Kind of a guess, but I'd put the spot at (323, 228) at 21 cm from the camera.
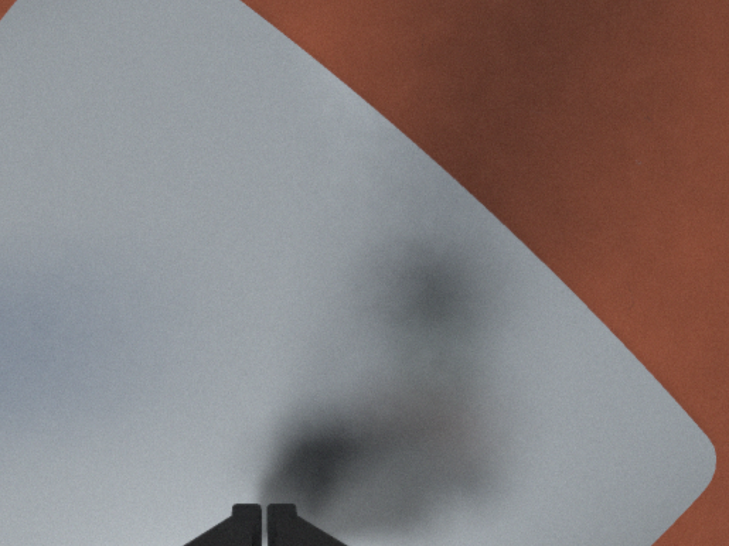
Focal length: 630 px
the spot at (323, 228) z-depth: 15.8 cm
